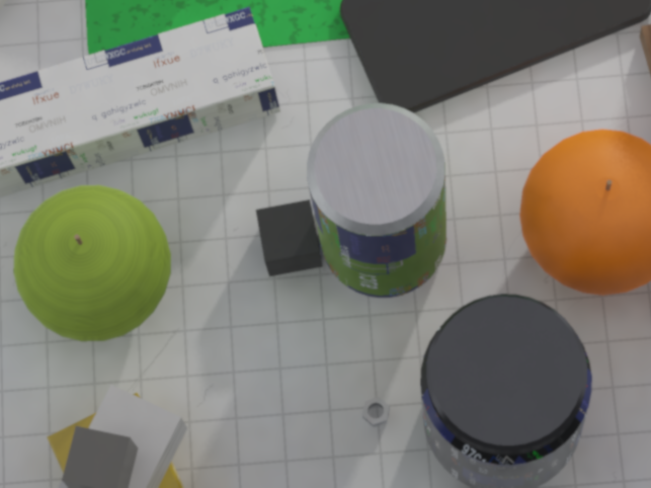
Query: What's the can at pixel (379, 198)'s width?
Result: Approximately 6.3cm.
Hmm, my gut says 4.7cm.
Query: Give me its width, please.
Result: Approximately 6.3cm.
